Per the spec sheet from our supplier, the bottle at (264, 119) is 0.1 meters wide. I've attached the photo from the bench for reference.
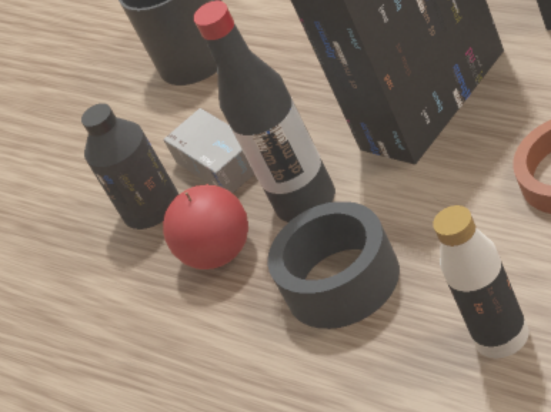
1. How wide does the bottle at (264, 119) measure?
0.1 meters
